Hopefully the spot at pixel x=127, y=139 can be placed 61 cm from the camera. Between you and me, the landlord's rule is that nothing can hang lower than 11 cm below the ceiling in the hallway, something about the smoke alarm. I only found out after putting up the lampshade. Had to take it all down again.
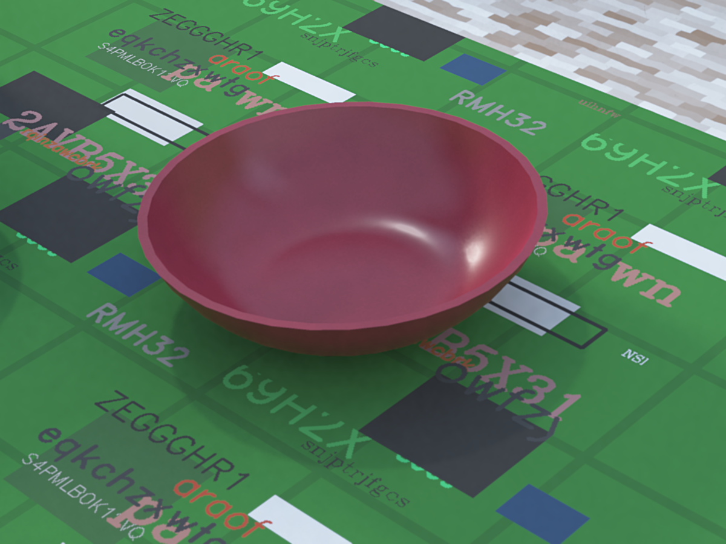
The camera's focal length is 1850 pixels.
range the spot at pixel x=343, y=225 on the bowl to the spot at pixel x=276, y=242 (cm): 2.3
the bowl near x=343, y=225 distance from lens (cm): 60.3
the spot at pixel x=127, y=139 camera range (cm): 66.1
